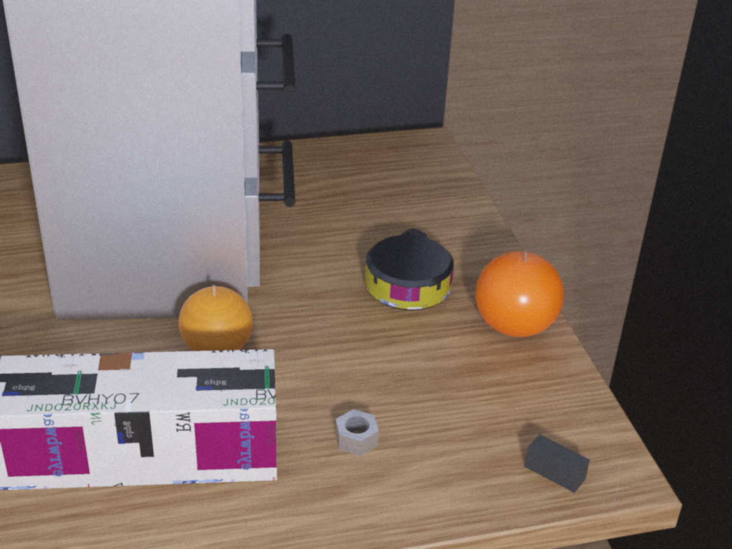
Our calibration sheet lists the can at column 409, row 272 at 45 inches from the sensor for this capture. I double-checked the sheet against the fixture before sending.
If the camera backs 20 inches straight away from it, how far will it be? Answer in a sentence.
Going by the figure you gave, it's 65 inches.
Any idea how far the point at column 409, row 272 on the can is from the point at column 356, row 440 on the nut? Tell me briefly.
Straight line: 9 inches.
